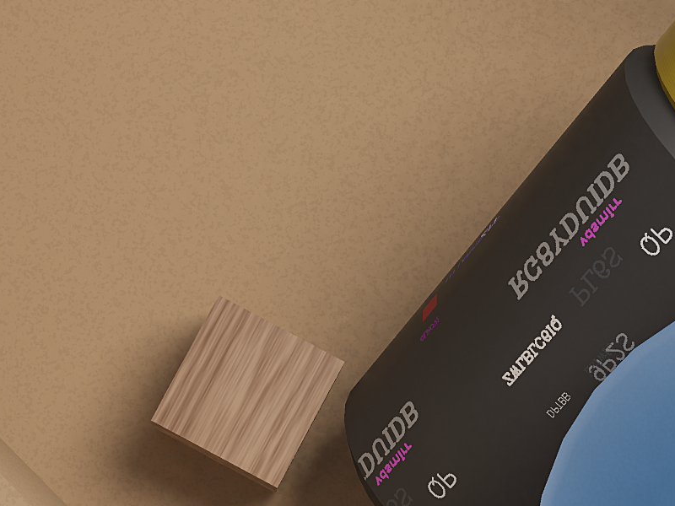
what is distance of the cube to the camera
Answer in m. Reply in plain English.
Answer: About 0.636 m.
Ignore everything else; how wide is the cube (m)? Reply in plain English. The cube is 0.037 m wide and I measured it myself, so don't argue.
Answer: I'll go with the given 0.037 m.
